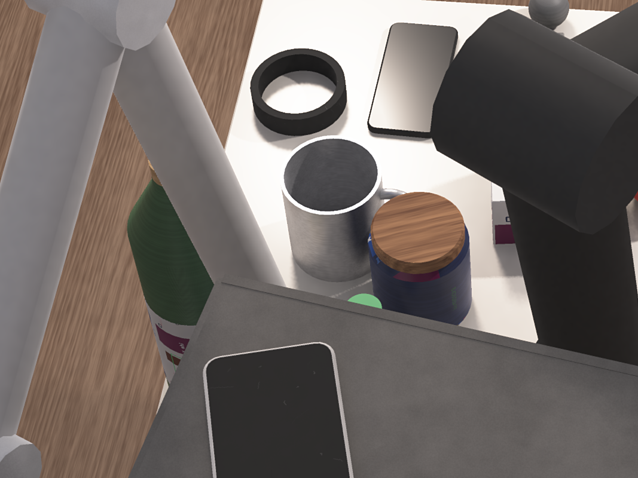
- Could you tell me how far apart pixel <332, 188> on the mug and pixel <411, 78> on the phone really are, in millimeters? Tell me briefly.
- About 166mm apart.
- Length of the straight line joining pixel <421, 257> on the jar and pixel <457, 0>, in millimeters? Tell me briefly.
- Roughly 1359mm.
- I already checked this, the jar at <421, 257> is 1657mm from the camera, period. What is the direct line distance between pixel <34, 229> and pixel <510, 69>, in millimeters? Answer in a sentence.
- It comes to 289mm.
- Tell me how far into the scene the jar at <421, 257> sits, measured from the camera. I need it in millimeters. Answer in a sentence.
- The answer is 1657mm.
